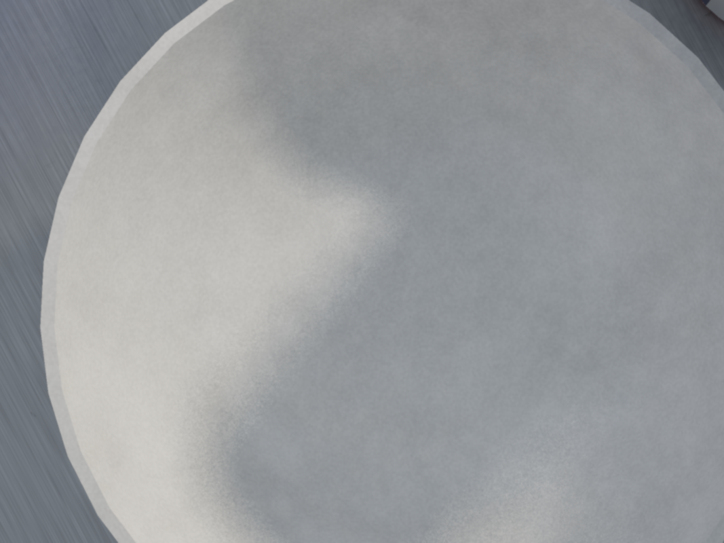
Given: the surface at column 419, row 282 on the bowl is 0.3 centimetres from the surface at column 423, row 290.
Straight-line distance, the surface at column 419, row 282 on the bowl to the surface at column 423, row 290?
0.3 centimetres.
